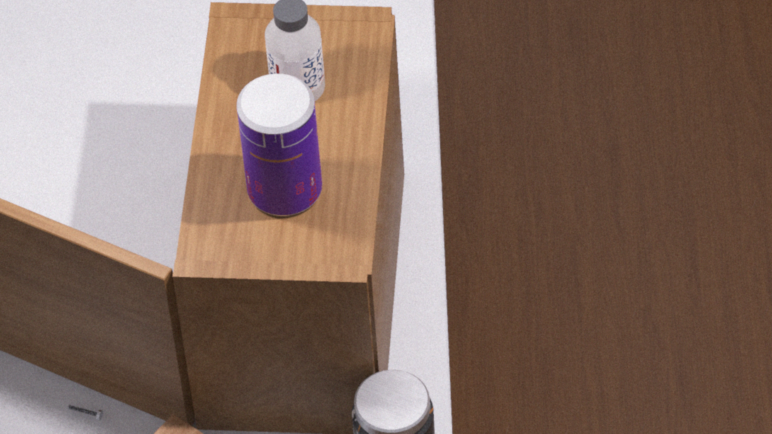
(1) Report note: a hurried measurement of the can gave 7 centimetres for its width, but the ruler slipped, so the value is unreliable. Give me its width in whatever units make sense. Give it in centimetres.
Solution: I'd say 6 centimetres.
